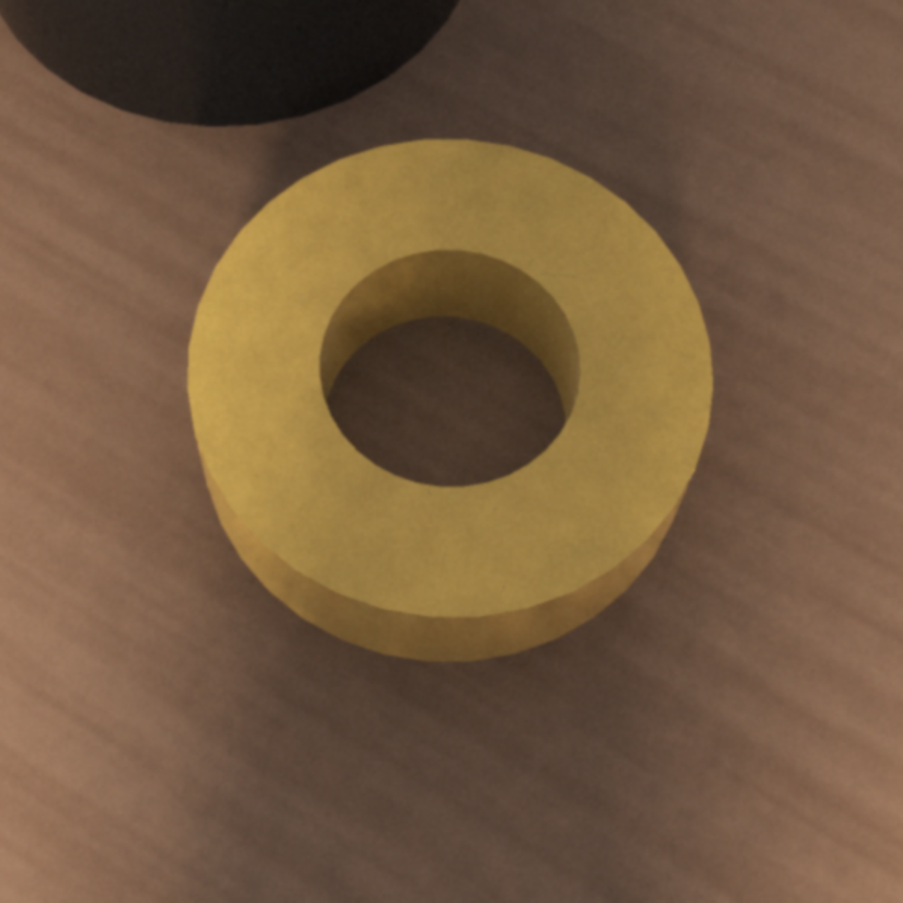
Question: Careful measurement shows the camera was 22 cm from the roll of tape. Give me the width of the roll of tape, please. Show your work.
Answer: Distance = 22.0 cm, as given
Edge pixels: (196, 442), (710, 356)
Span in pixels = √((710 - 196)² + (442 - 356)²) = 521 px
Focal length ≈ 1870 px
Actual span = distance × span in pixels / focal length = 22.0 × 521 / 1870 = 6.1 cm
